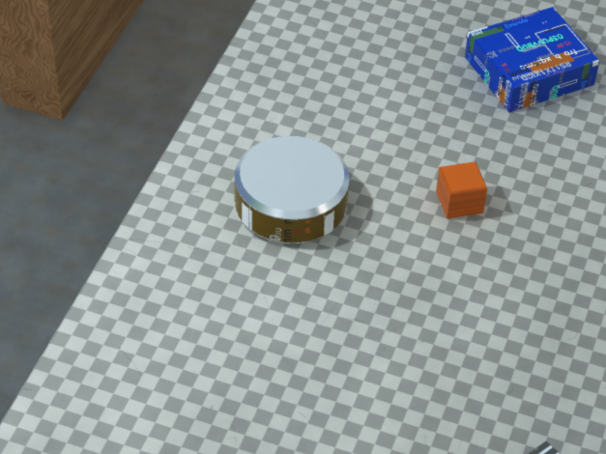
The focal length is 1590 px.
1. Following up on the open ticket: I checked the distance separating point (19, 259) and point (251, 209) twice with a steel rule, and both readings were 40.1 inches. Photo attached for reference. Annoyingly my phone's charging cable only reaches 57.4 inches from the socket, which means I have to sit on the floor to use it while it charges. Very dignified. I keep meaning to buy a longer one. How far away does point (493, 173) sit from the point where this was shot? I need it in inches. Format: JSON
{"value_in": 48.4}
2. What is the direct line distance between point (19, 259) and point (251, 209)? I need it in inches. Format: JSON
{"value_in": 40.1}
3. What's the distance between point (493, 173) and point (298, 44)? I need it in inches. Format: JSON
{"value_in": 8.2}
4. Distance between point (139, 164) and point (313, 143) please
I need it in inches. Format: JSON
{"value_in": 42.2}
